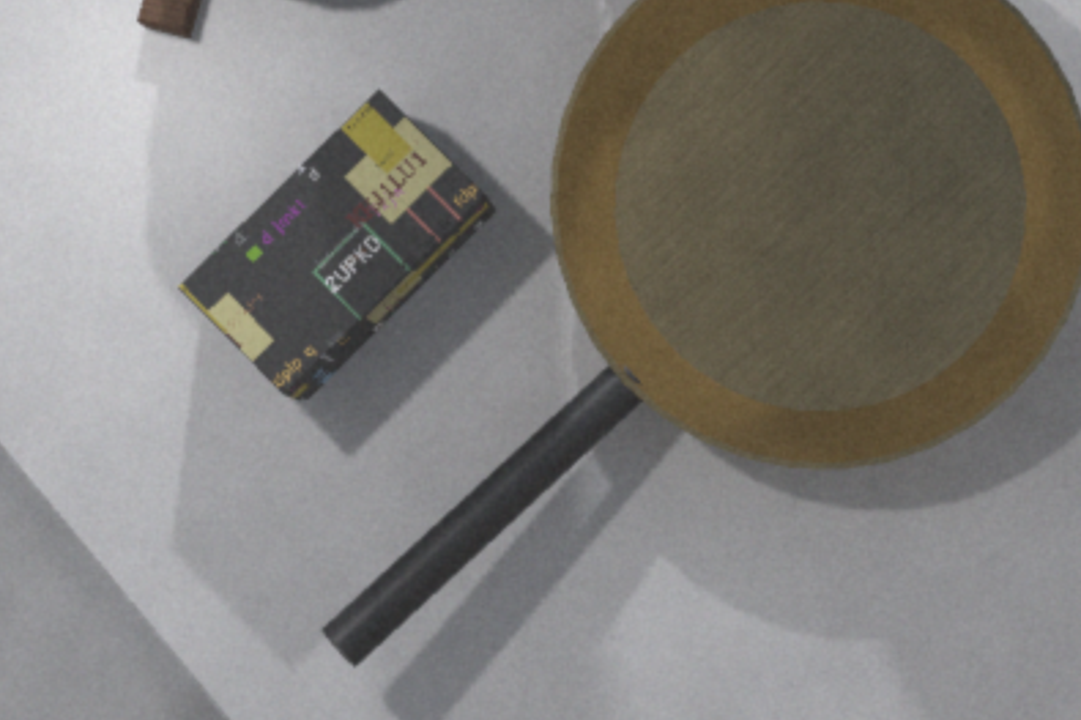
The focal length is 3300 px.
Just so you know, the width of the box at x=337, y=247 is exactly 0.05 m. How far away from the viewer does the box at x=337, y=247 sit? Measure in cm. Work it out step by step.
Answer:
Actual span = 5.0 cm (your figure)
Endpoints: (279, 189), (397, 307)
Span in pixels = sqrt((397 - 279)**2 + (307 - 189)**2) = 167 px
Distance from the camera = focal length * actual span / span in pixels = 3300 * 5.0 / 167 = 98.8 cm
